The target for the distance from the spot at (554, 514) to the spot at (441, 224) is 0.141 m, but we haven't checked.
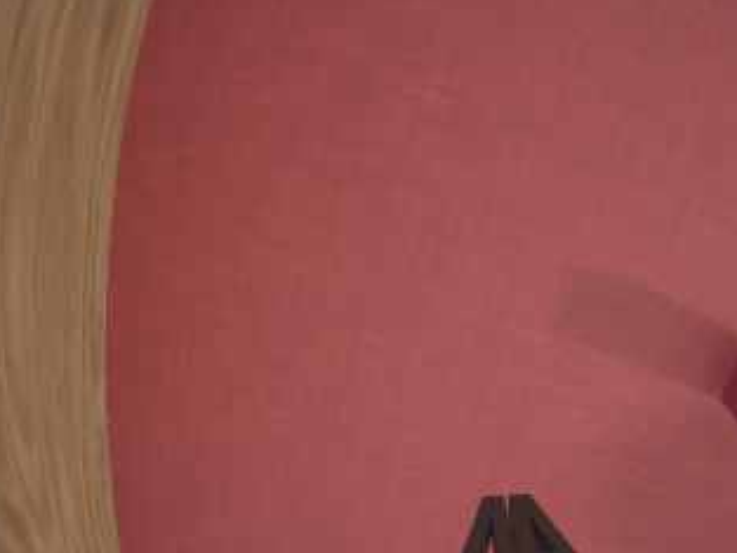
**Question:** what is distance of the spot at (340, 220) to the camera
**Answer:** 0.218 m

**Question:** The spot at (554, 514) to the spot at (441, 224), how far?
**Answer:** 0.158 m

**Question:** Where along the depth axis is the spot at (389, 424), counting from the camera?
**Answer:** 0.242 m

